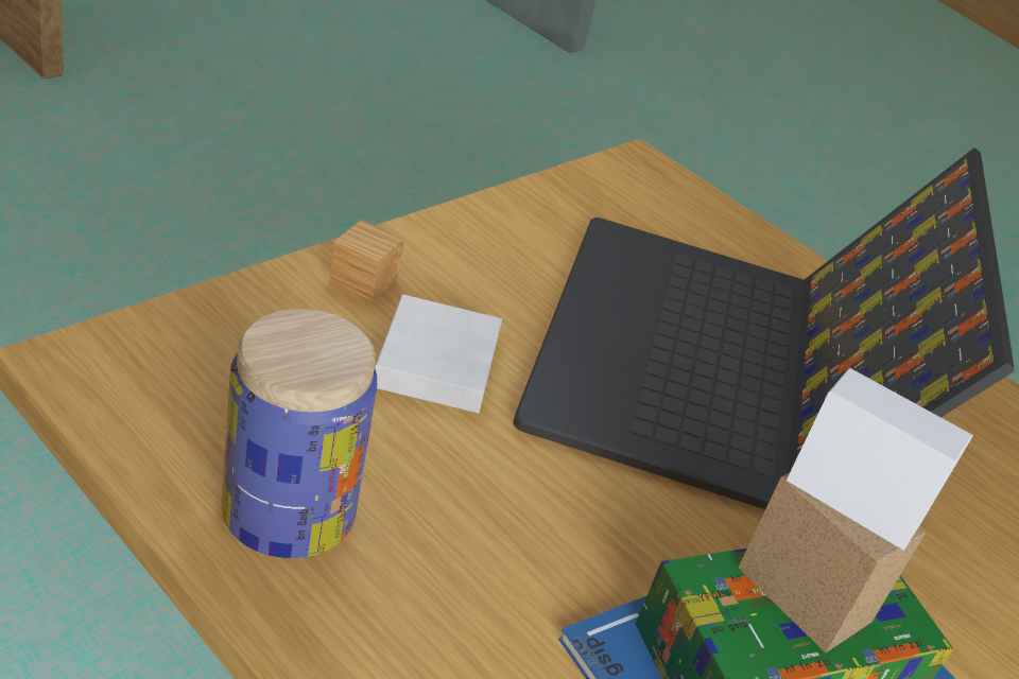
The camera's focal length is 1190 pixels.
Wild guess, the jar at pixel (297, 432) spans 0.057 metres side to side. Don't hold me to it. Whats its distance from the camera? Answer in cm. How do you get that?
Actual size ≈ 8.3 cm
Opposite edges: (227, 426), (367, 440)
Size in the image = √((367 - 227)² + (440 - 426)²) = 141 px
Depth = focal length · actual size / size in the image = 1190 · 8.3 / 141 = 70.0 cm
